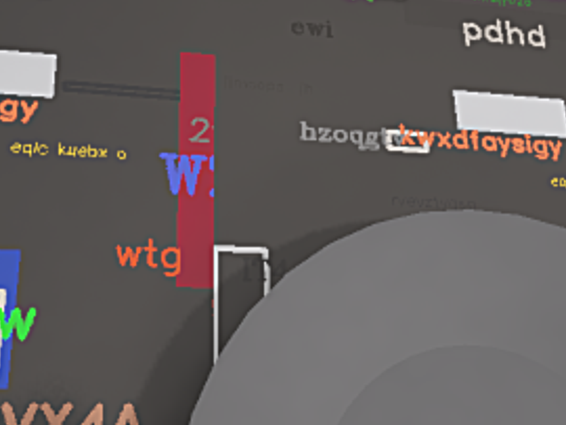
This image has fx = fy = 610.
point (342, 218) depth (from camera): 24 centimetres
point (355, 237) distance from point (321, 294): 2 centimetres
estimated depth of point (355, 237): 21 centimetres
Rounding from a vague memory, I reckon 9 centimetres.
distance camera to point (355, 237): 21 centimetres
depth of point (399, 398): 21 centimetres
